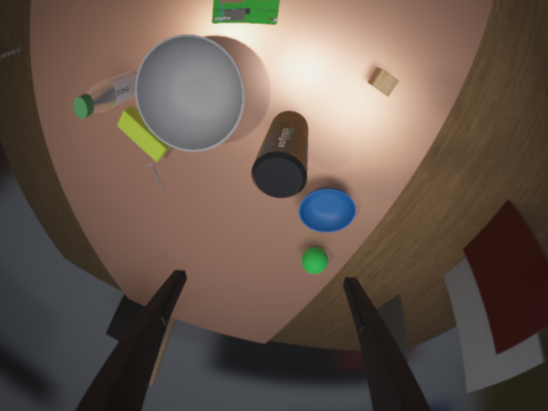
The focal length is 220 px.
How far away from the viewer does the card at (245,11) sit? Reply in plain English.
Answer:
In camera coordinates, the card at (245,11) has a depth of 7.9 inches.
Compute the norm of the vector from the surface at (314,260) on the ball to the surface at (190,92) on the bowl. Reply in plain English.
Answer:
The segment joining the surface at (314,260) on the ball and the surface at (190,92) on the bowl has a length of 14.6 inches.
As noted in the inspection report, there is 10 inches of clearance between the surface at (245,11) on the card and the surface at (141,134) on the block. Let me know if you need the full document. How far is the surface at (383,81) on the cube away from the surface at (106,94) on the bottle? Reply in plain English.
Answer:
The distance from the surface at (383,81) on the cube to the surface at (106,94) on the bottle is 14 inches.
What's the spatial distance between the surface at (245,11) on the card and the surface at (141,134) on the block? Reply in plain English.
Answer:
The 3D distance between the surface at (245,11) on the card and the surface at (141,134) on the block comes to 10 inches.
